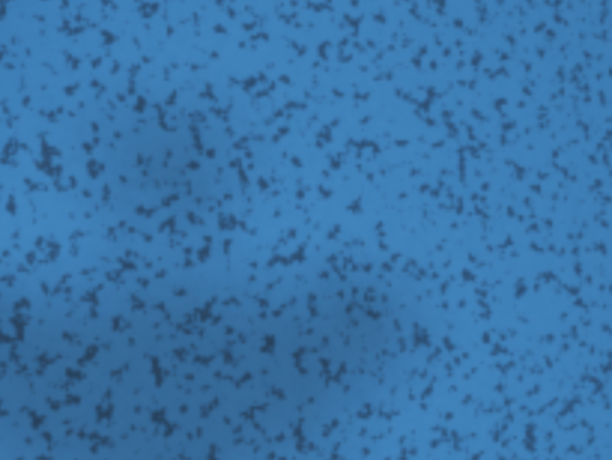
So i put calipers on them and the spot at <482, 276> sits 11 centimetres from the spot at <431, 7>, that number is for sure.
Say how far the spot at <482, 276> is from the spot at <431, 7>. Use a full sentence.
The spot at <482, 276> and the spot at <431, 7> are 11 centimetres apart.
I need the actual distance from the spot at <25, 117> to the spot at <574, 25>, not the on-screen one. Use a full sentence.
As the crow flies, the spot at <25, 117> to the spot at <574, 25> is 23.7 centimetres.
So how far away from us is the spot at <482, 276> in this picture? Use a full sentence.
The range from the camera to the spot at <482, 276> is 41.2 centimetres.
